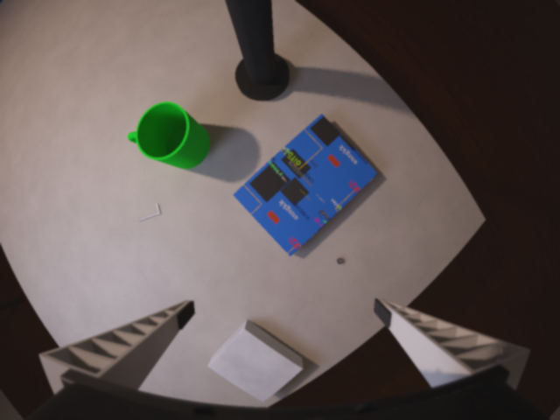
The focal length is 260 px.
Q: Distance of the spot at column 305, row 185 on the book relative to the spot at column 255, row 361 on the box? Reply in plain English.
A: Roughly 29.4 centimeters in a straight line.
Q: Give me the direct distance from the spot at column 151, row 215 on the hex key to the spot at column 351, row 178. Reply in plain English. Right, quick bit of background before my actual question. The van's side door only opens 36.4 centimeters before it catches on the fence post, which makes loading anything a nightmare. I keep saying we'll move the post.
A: ~33 centimeters
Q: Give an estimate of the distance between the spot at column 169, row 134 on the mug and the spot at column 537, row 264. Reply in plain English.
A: My estimate is 243.7 centimeters.
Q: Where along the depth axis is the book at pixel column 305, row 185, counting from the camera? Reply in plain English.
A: Looks like 38.4 centimeters.
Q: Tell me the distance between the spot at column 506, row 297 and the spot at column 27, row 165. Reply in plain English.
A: approx 251.9 centimeters
